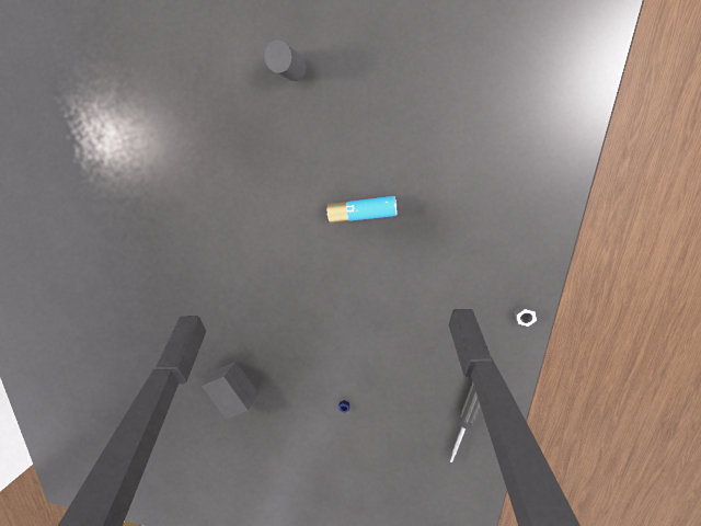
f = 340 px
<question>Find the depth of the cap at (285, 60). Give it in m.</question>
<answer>0.203</answer>
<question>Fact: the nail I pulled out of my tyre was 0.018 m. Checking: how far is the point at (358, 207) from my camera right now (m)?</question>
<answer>0.241</answer>
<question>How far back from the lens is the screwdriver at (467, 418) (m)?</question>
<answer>0.285</answer>
